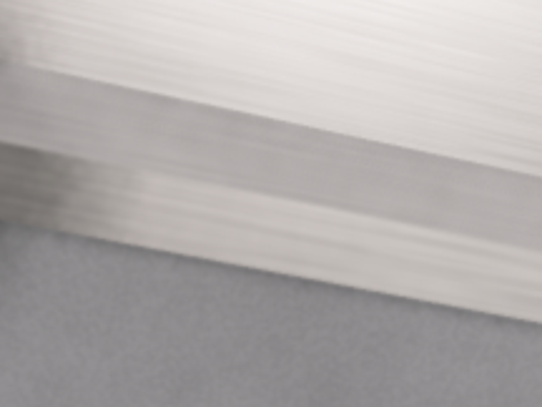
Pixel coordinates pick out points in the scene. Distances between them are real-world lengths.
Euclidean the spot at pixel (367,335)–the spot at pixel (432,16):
40 mm
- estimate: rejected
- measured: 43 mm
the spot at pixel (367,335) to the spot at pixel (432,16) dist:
43 mm
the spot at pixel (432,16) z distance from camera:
112 mm
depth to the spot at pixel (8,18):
102 mm
